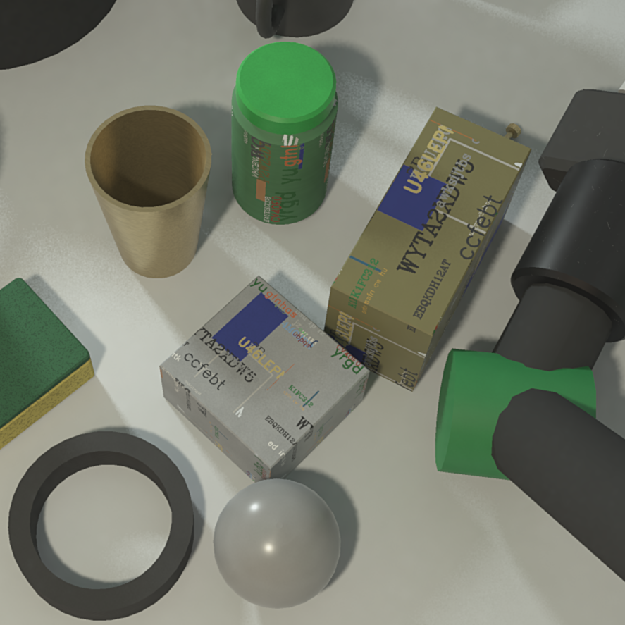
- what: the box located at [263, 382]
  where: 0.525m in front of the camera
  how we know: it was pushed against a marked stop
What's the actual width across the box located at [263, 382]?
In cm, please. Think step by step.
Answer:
Depth = 52.5 cm (from the question)
Endpoints: (203, 325), (324, 438)
Size in the image = sqrt((324 - 203)**2 + (438 - 325)**2) = 166 px
Focal length ~ 1190 px
Physical size = depth * size in the image / focal length = 52.5 * 166 / 1190 = 7.3 cm
